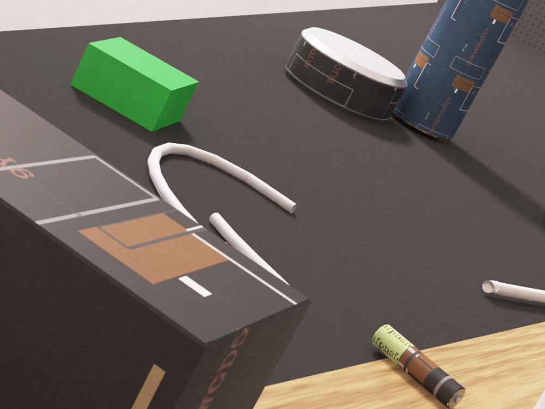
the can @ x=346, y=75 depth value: 90 centimetres
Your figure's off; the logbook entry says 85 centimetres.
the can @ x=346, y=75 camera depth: 85 centimetres
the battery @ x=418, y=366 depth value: 50 centimetres
